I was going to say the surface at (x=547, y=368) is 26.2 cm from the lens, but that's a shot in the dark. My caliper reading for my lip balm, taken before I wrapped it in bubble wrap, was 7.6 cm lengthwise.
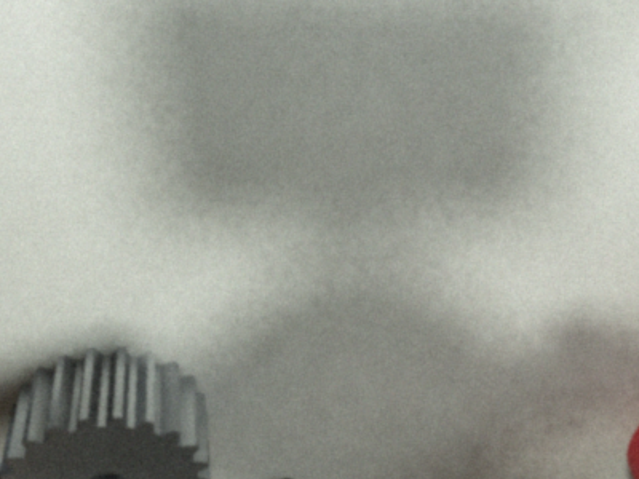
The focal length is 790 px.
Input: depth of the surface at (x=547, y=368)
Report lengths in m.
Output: Roughly 0.217 metres
